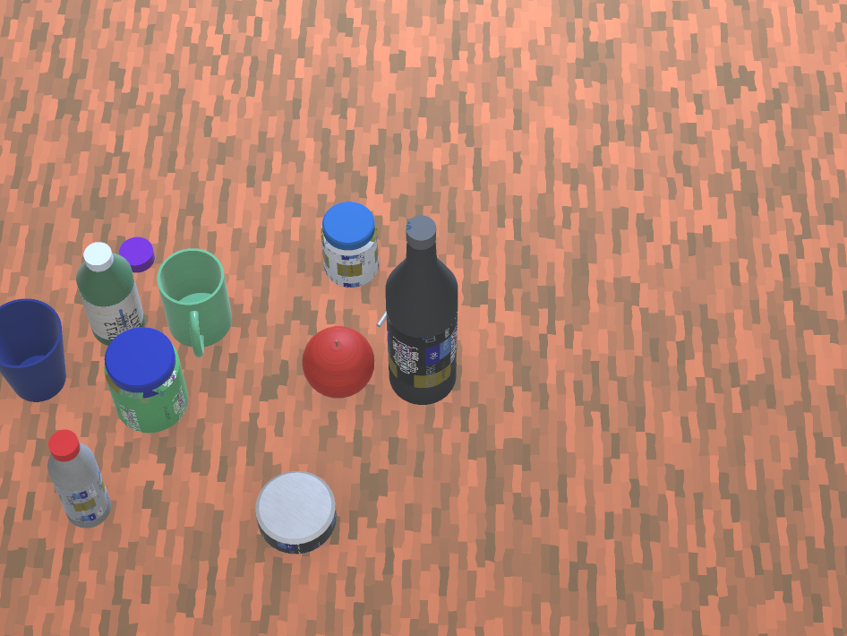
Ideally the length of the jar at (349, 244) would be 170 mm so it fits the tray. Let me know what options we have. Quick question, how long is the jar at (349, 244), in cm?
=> I'd say 10 cm.
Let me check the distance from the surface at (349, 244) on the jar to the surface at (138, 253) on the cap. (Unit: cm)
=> It comes to 26 cm.
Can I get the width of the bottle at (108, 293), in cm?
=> Close to 6 cm.
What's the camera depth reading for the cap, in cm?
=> The depth is 207 cm.
